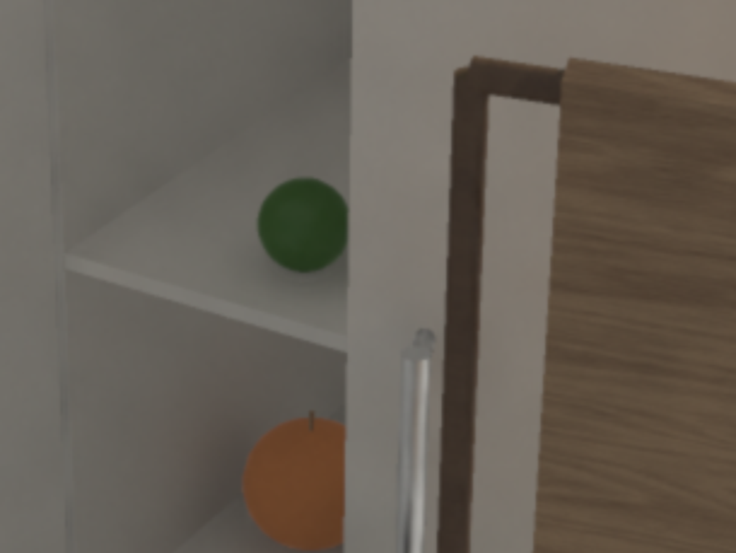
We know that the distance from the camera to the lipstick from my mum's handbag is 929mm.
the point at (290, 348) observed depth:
1435mm
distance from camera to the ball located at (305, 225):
1190mm
